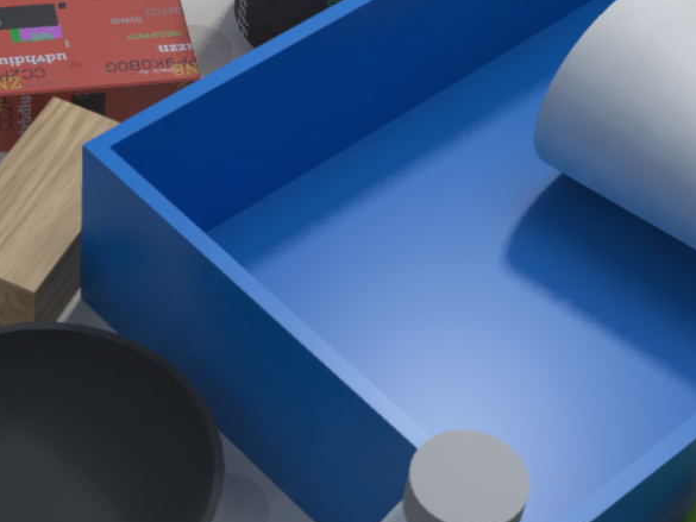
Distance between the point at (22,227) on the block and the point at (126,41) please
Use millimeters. Approximately 99 millimetres
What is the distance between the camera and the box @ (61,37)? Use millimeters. Approximately 746 millimetres
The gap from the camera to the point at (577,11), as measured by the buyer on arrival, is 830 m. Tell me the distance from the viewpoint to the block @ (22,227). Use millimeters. Approximately 683 millimetres
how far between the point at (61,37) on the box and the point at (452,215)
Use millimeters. Approximately 155 millimetres
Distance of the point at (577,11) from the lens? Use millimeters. 830 m can't be right. It looks like about 826 millimetres.
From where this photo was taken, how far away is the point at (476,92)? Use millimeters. Approximately 789 millimetres
